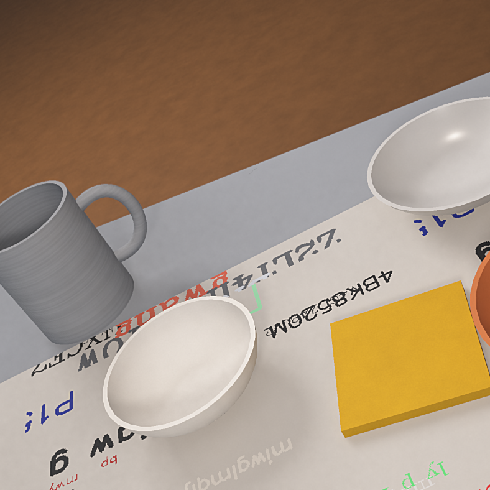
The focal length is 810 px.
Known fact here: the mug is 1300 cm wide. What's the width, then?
I think there's been a mix-up: it looks like 11.2 cm, not 1300 cm.

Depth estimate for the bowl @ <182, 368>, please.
51.6 cm.

